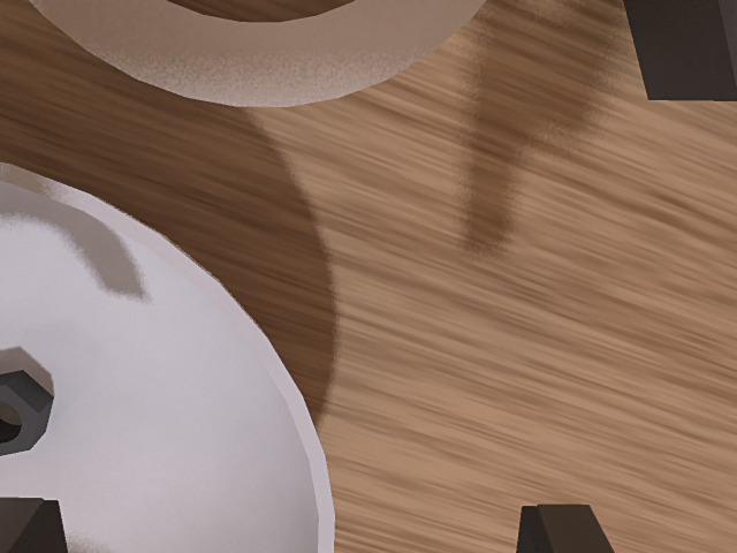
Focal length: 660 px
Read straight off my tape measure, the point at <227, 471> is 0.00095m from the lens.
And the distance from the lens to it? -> About 0.155m, going by the photo. Is 0.00095m a typo?
